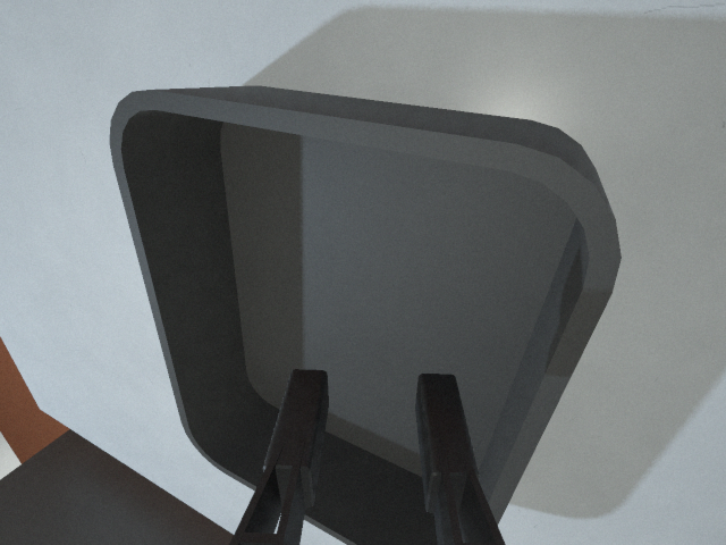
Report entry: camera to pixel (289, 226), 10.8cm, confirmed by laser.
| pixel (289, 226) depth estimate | 10.8cm |
